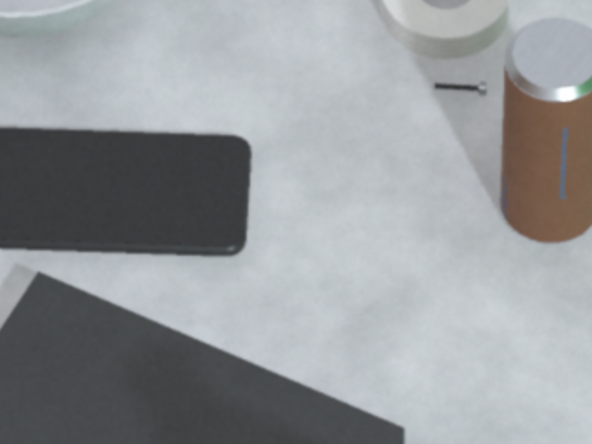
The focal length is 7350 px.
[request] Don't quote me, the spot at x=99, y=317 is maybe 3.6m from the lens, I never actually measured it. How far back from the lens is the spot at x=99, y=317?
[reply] 3.8m
